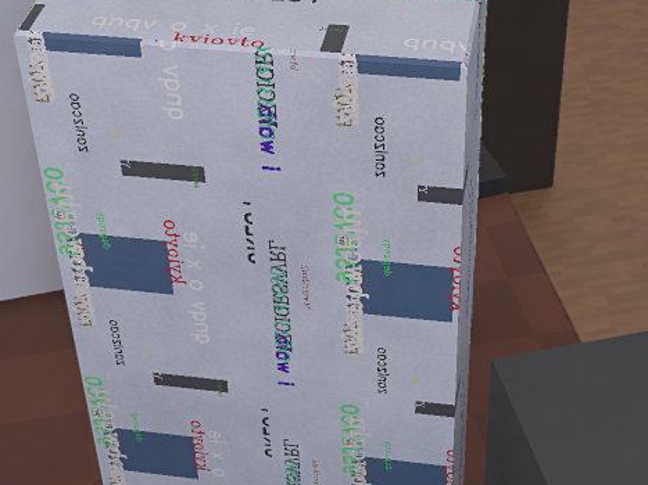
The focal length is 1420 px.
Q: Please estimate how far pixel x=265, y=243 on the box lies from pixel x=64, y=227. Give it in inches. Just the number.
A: 1.7
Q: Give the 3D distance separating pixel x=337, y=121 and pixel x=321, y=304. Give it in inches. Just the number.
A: 1.9
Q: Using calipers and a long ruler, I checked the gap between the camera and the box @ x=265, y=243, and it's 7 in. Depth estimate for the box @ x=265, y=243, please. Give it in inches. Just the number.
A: 7
